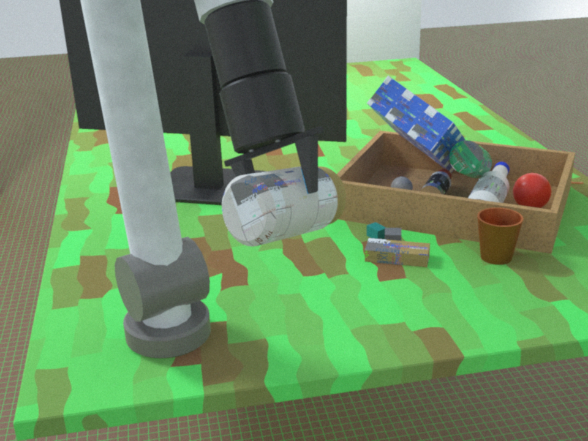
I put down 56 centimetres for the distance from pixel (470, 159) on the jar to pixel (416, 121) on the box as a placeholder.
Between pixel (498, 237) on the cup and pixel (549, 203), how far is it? My estimate is 28.8 centimetres.
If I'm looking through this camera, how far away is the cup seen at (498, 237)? About 123.5 centimetres from the camera.
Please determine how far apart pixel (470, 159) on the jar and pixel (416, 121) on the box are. Around 11.9 centimetres.
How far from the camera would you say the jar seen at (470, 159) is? Depth: 138.4 centimetres.
